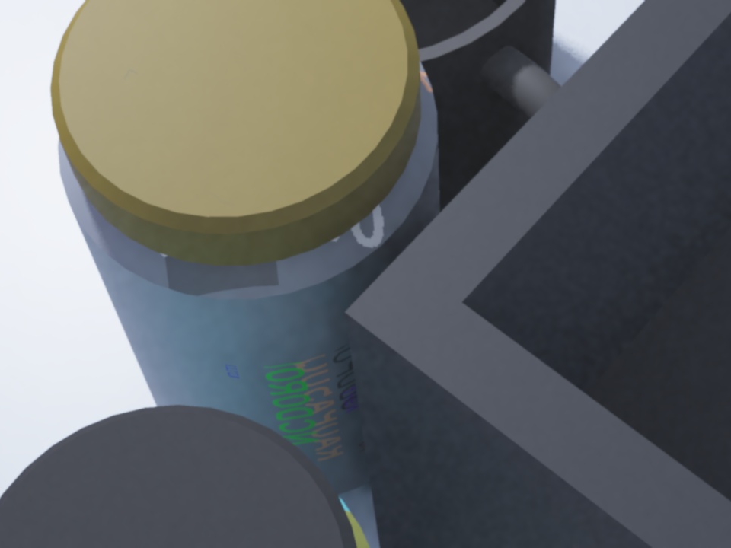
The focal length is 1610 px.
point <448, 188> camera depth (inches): 15.1
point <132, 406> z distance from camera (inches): 15.1
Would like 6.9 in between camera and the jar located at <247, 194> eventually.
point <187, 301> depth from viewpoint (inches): 10.9
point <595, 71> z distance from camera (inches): 10.9
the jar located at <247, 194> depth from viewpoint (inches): 10.2
